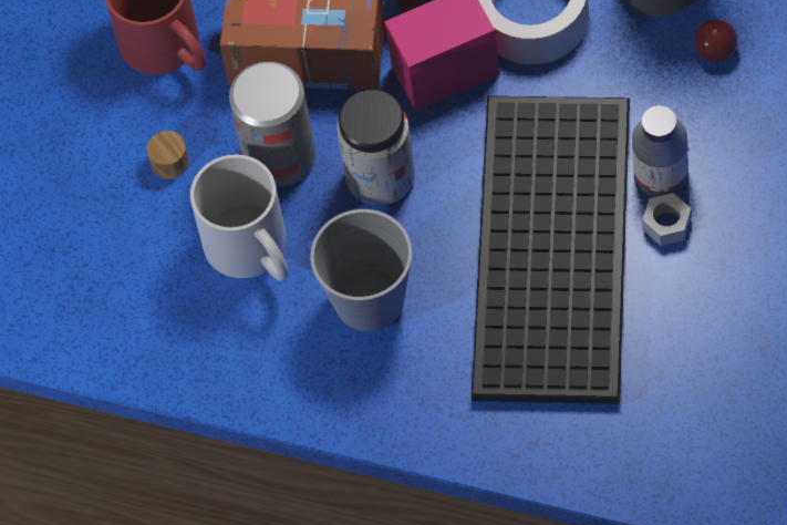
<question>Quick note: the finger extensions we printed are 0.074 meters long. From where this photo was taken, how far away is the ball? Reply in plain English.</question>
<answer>Roughly 3.57 meters.</answer>
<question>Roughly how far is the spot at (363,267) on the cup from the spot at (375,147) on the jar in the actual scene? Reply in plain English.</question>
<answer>0.12 meters</answer>
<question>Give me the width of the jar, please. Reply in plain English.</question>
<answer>roughly 0.06 meters</answer>
